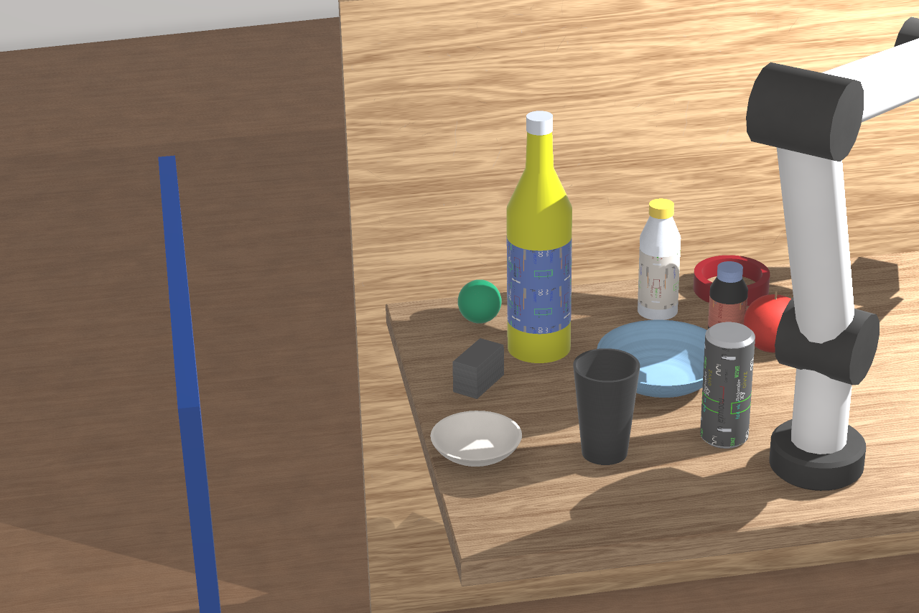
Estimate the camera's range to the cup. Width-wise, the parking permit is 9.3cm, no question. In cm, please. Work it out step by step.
Real size ≈ 6.0 cm
Endpoints: (577, 409), (633, 403)
Size in pixels = sqrt((633 - 577)^2 + (409 - 403)^2) = 56 px
Focal length ≈ 1870 px
Distance = focal length * real size / size in pixels = 1870 * 6.0 / 56 = 200.4 cm
